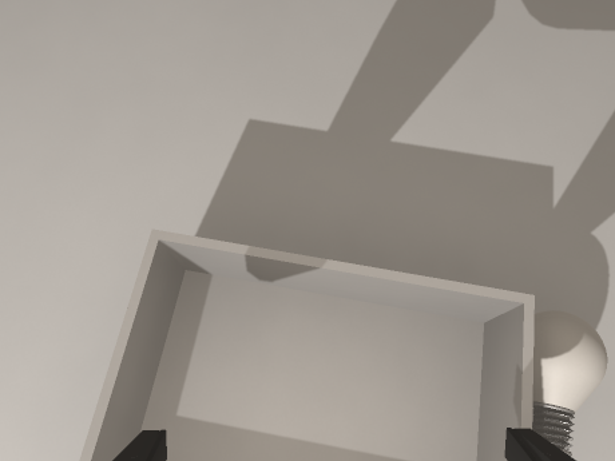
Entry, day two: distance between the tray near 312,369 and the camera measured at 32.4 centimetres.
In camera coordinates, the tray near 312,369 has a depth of 32.4 centimetres.
